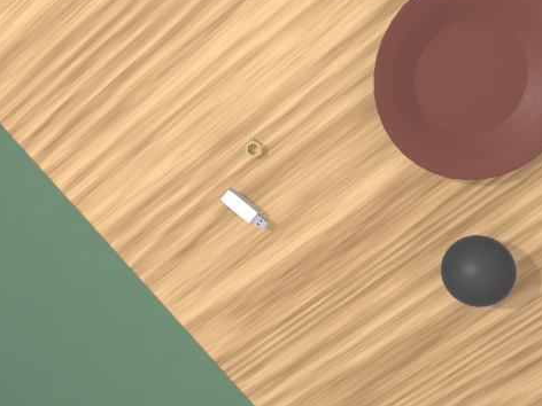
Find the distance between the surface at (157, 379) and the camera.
About 1.435 m
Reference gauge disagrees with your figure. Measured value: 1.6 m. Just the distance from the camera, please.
1.6 m
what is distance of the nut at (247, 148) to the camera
About 0.47 m
